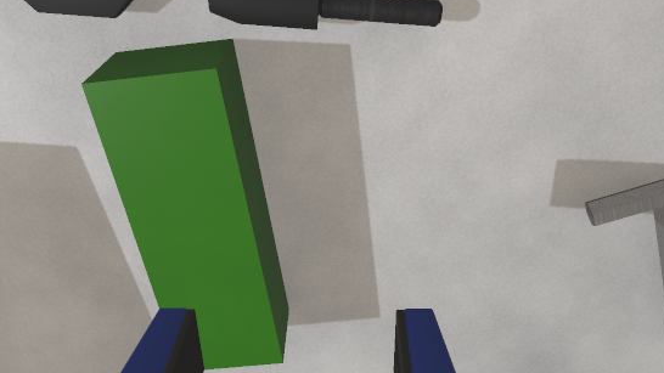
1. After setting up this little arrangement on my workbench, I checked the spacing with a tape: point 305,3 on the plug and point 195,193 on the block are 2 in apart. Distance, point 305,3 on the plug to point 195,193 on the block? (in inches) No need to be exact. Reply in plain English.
The answer is 2 in.
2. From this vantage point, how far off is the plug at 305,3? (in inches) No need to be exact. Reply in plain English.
5 in.
